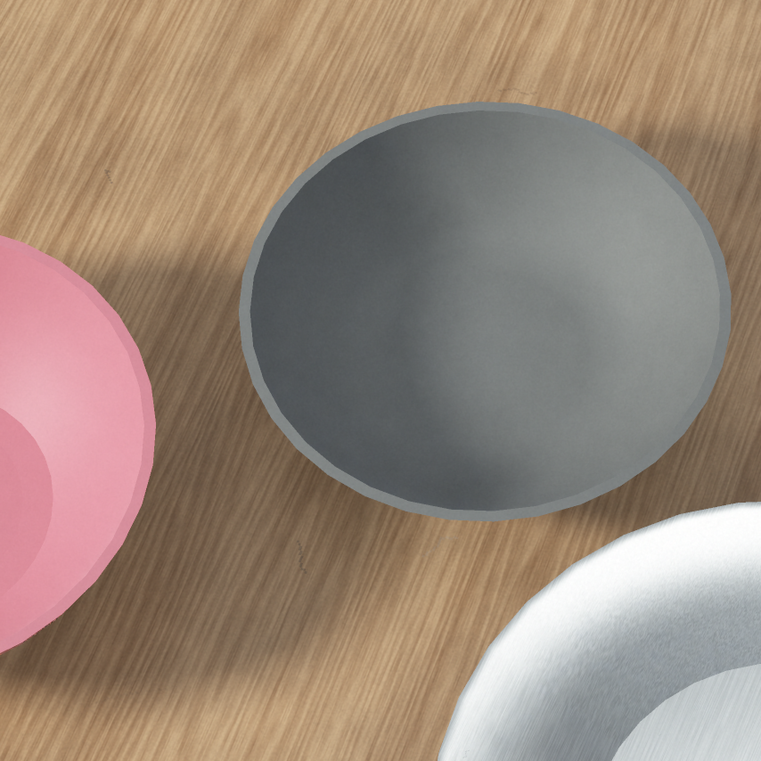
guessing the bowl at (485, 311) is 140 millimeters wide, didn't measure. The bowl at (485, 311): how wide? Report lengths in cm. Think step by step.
Depth: about 77.9 cm
Edge pixels: (239, 311), (730, 311)
Span in the image = 730 - 239 = 491 px
Focal length: about 2950 px
True span = depth * span in the image / focal length = 77.9 * 491 / 2950 = 13.0 cm
